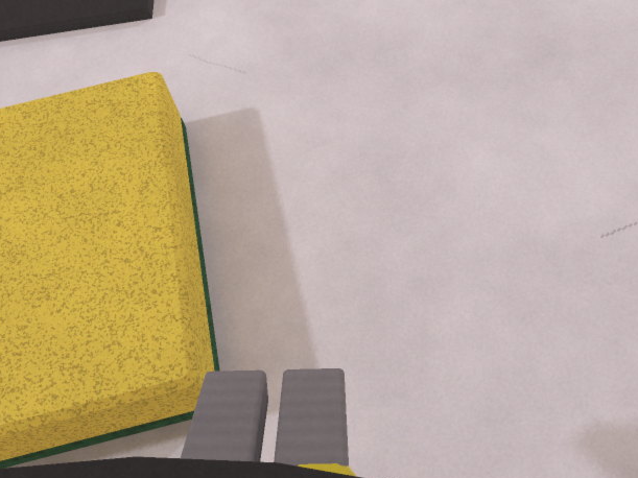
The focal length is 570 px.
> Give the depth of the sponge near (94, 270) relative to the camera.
15.9 centimeters
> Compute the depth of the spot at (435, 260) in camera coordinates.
18.1 centimeters
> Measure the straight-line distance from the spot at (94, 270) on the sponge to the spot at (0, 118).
7.5 centimeters
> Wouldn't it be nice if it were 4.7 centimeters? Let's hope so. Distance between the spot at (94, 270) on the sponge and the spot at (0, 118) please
7.5 centimeters
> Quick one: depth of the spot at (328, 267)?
18.4 centimeters
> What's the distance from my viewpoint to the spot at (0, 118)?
19.4 centimeters
